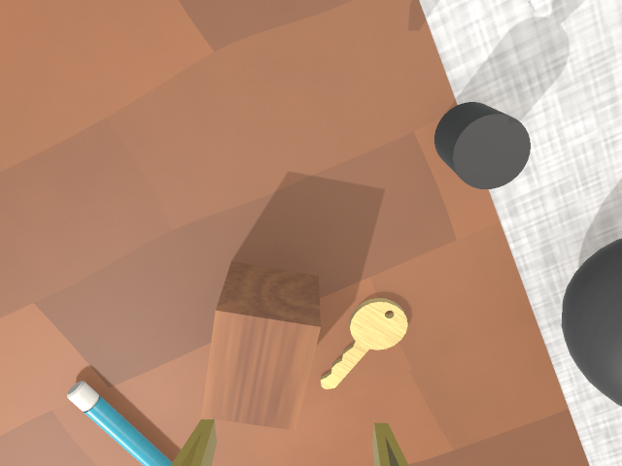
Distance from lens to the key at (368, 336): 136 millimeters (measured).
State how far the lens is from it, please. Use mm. The camera is separated from the key at (368, 336) by 136 millimeters.
